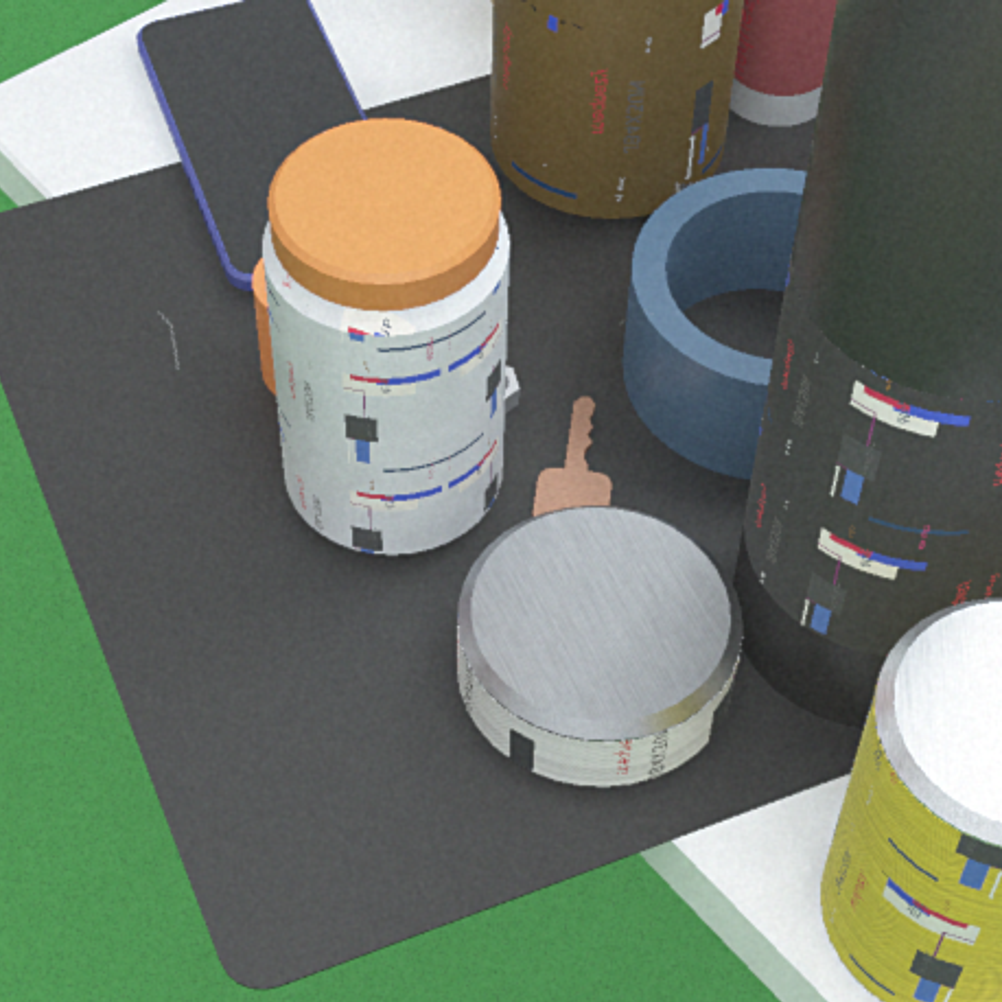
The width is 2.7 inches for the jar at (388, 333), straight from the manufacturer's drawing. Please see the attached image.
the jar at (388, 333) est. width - 2.7 inches
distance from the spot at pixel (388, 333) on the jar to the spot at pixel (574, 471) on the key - 5 inches
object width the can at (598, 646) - 3.3 inches
